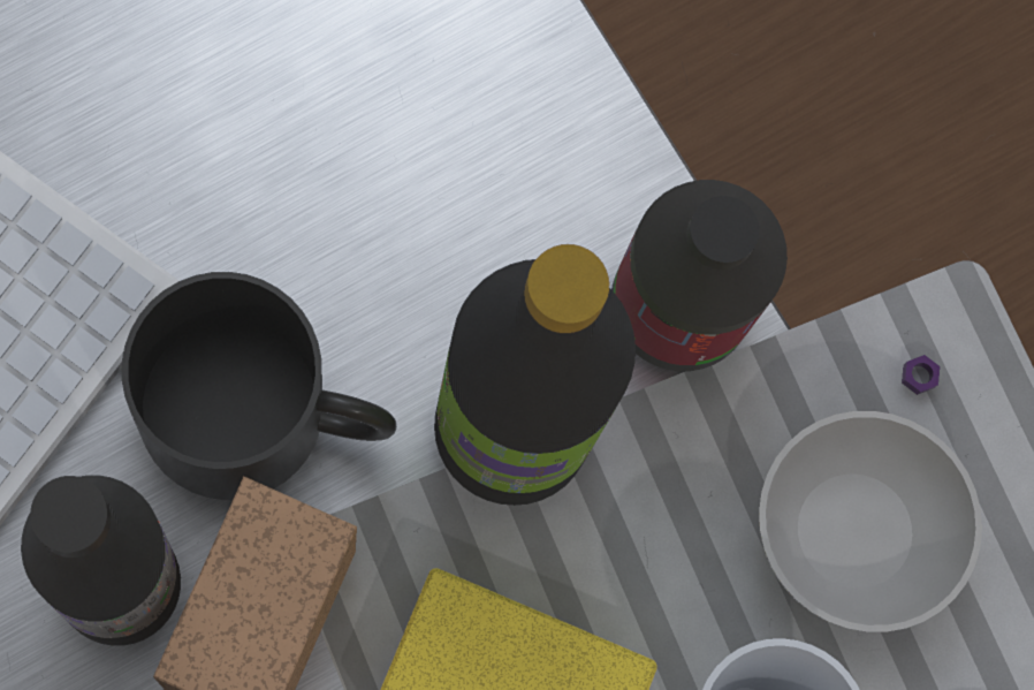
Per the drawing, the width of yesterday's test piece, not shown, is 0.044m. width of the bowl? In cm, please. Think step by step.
Depth ≈ 116.5 cm
Edges: (760, 521), (981, 521)
Span in pixels = 981 − 760 = 221 px
Focal length ≈ 2490 px
Actual span = depth × span in pixels / focal length = 116.5 × 221 / 2490 = 10.3 cm
